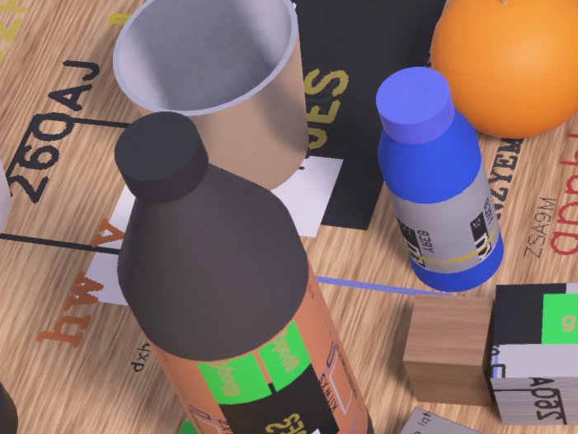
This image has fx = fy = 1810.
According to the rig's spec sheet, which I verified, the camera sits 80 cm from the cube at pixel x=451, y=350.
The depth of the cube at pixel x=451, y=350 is 80 cm.
